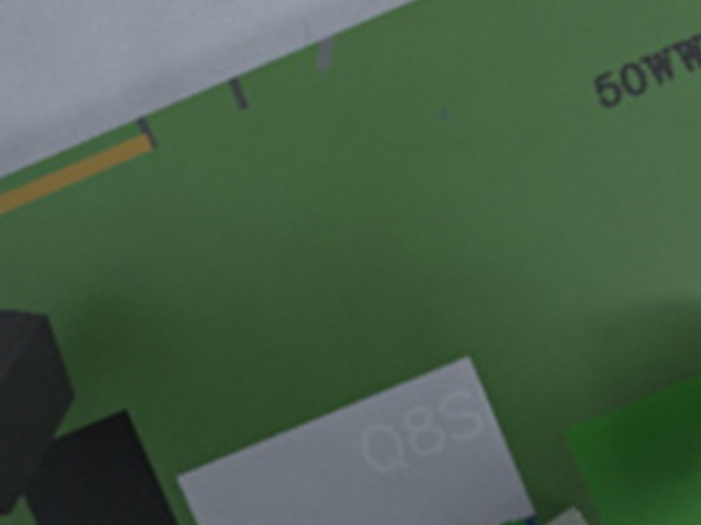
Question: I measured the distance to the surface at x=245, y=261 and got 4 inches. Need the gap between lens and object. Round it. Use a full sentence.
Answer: The camera sees the surface at x=245, y=261 at a depth of 4 inches.

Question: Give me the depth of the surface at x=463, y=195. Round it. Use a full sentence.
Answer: The camera depth at the surface at x=463, y=195 is 4 inches.

